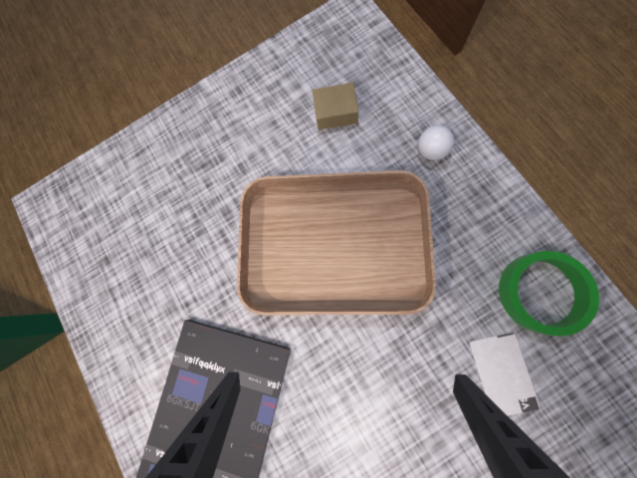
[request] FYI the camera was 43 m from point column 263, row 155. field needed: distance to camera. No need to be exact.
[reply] 43 m can't be right. It looks like about 43 cm.
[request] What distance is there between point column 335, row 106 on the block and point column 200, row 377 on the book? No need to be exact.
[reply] ~39 cm.
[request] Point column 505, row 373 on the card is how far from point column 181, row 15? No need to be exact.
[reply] ~210 cm.
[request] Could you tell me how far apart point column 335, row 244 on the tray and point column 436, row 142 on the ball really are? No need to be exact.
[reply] ~18 cm.
